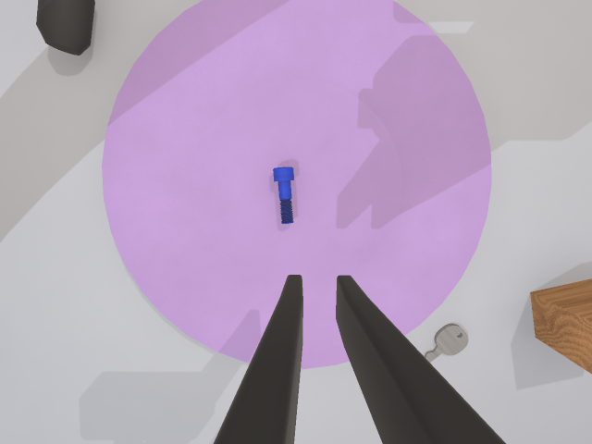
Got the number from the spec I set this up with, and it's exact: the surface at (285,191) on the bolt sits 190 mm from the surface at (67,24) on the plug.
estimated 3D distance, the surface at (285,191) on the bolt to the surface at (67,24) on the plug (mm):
190
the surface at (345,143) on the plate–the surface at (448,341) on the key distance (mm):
200
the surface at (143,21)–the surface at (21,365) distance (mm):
321
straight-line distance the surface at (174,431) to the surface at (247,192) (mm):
241
